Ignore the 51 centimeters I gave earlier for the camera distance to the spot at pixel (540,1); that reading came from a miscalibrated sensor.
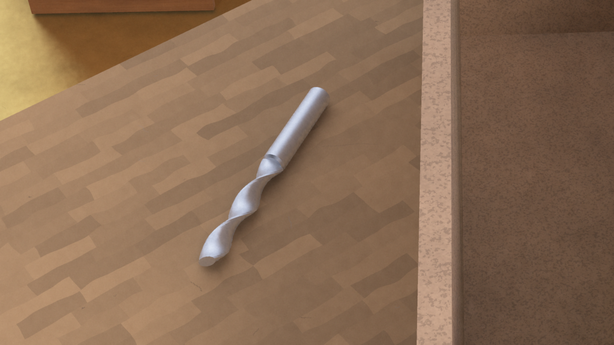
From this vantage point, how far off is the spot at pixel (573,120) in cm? 63.3 centimeters
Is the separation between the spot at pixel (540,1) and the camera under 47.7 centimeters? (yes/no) no
